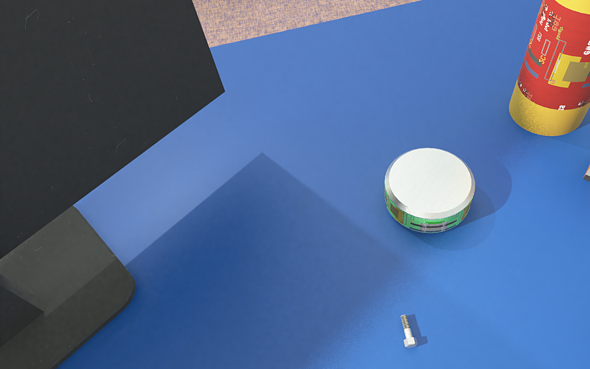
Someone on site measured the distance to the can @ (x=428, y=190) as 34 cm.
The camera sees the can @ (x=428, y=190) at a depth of 34 cm.
